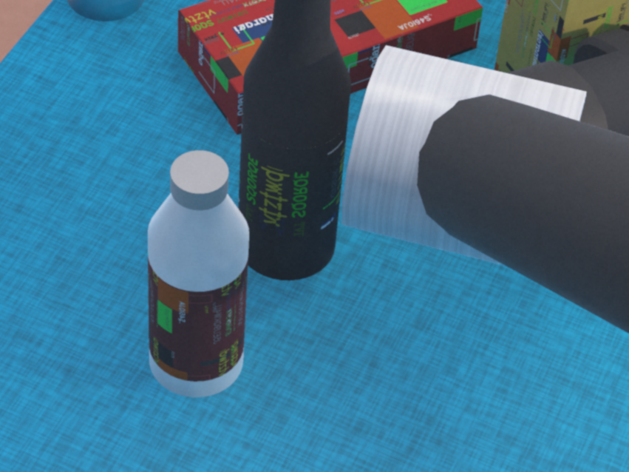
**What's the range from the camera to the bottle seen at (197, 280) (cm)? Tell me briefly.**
About 100 cm.

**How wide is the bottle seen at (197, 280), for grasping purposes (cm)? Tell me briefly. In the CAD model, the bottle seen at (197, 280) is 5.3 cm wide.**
5.3 cm

